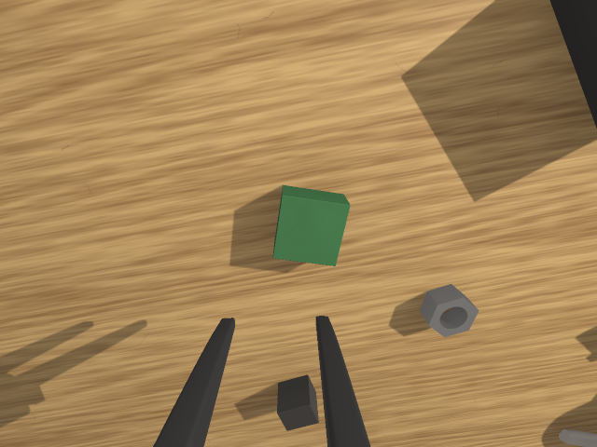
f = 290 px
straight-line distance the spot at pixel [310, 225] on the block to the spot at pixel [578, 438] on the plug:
35.9 centimeters
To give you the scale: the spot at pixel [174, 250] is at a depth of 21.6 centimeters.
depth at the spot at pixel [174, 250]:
21.6 centimeters
